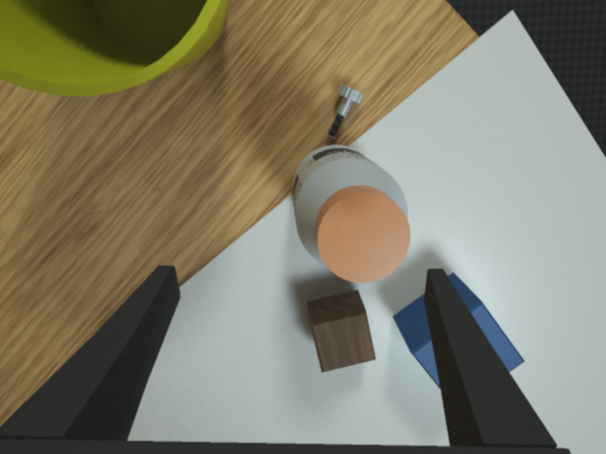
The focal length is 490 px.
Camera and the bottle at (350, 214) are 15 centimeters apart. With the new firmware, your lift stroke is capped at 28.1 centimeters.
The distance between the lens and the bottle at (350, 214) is 15 centimeters.
